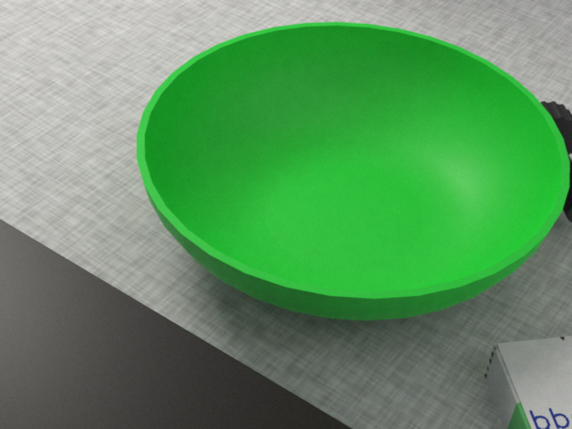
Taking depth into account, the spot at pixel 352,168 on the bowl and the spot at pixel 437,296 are 4.5 inches apart.
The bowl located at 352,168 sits 15.6 inches from the camera.
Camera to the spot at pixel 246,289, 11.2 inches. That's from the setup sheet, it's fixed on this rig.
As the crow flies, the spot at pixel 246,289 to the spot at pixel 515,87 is 5.5 inches.
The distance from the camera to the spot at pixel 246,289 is 11.2 inches.
